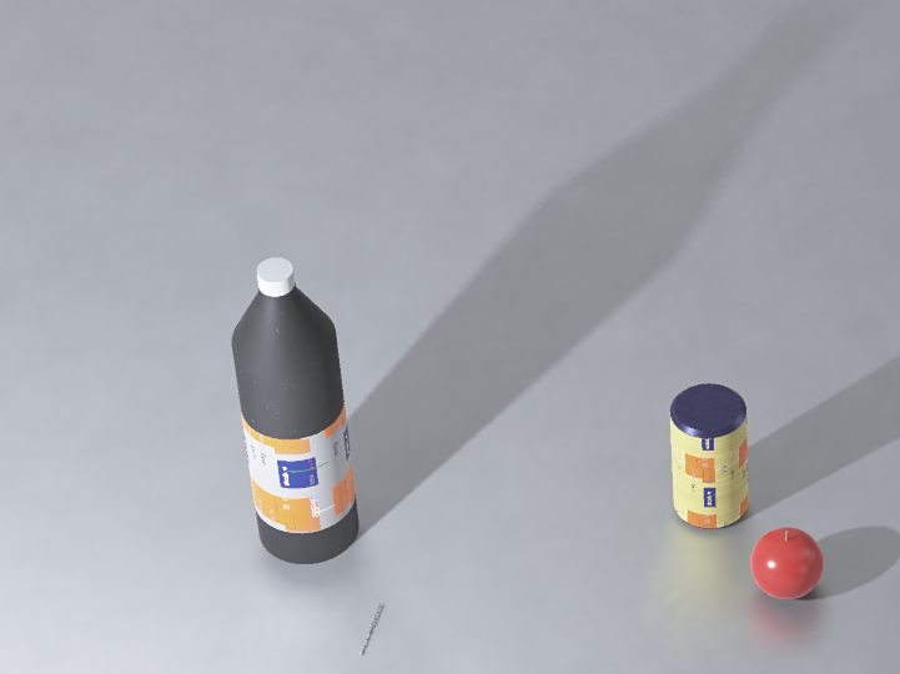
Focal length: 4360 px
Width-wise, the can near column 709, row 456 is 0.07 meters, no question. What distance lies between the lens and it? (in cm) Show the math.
Real size = 7.0 cm (as stated)
Endpoints: (672, 457), (747, 455)
Size in pixels = √((747 - 672)² + (457 - 455)²) = 75 px
Depth = focal length · real size / size in pixels = 4360 · 7.0 / 75 = 406.9 cm
